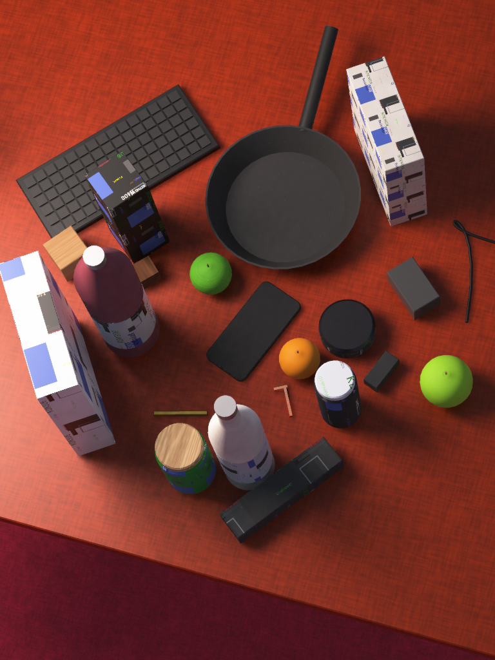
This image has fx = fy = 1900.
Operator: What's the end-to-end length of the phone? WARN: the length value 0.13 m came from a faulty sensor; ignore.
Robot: 0.15 m.
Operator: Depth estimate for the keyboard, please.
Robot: 3 m.
